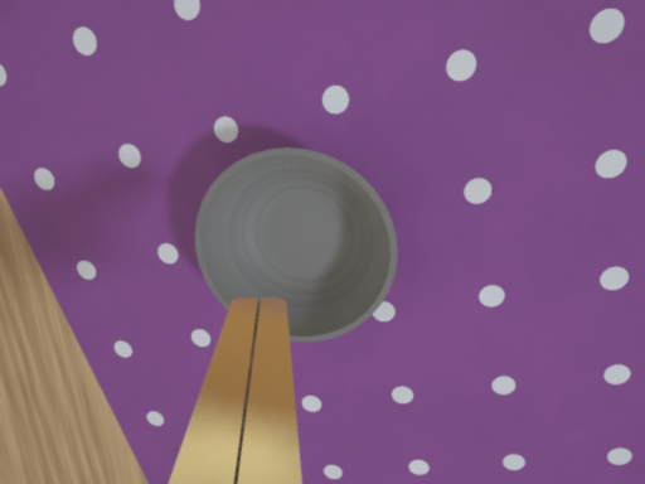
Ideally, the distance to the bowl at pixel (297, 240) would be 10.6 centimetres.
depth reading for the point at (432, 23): 16.4 centimetres
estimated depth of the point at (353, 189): 17.6 centimetres
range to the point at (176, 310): 23.3 centimetres
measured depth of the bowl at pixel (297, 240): 20.1 centimetres
